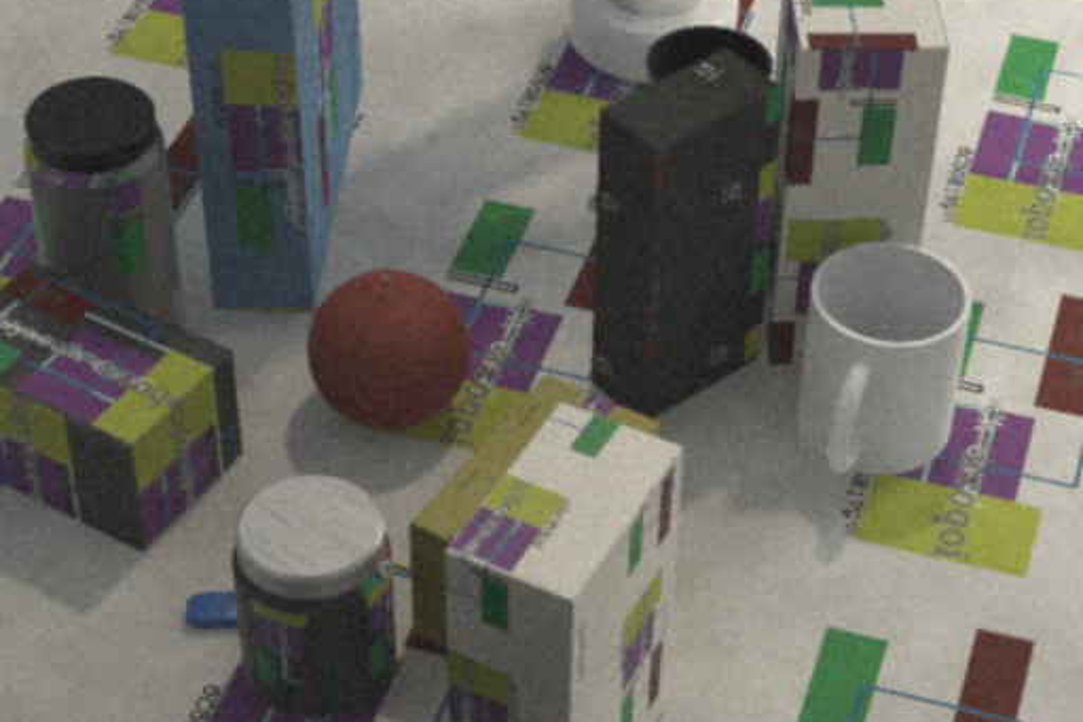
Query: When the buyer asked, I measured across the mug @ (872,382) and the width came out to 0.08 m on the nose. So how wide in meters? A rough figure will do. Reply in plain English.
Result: Measured across, the mug @ (872,382) comes to 0.08 m.
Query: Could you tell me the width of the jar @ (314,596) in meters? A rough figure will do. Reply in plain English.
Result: The physical width of the jar @ (314,596) comes out to 0.07 m.
